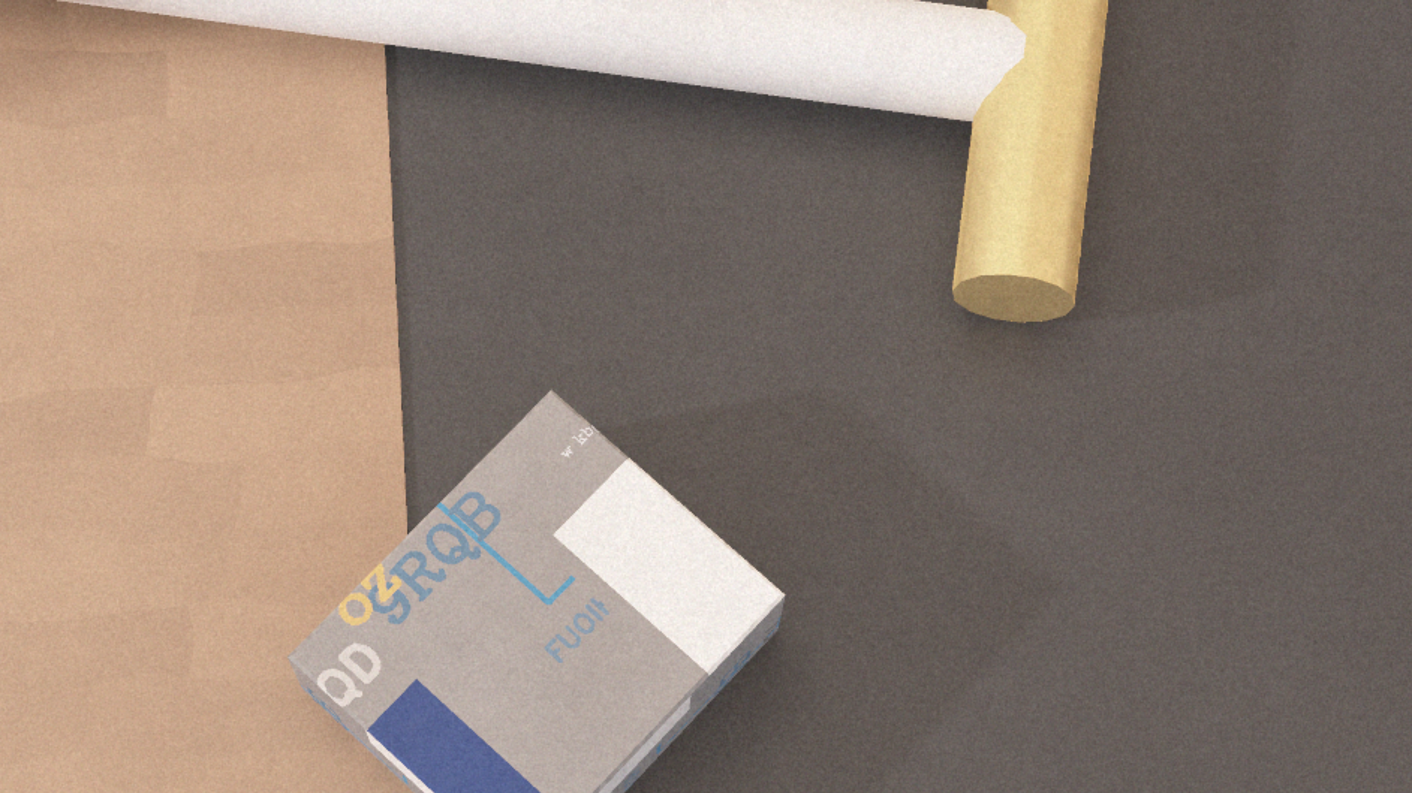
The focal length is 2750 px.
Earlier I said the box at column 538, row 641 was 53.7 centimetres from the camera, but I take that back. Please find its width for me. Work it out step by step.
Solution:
Depth ~ 57.0 cm
Opposite edges: (401, 782), (671, 496)
Apparent size = sqrt((671 - 401)**2 + (782 - 496)**2) = 393 px
True size = depth * apparent size / focal length = 57.0 * 393 / 2750 = 8.1 cm
